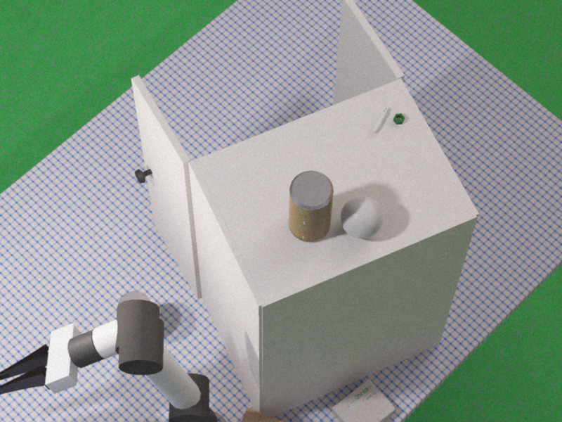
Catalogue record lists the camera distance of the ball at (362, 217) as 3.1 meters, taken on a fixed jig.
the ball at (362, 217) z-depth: 3.1 meters
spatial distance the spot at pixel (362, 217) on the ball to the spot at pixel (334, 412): 0.86 meters
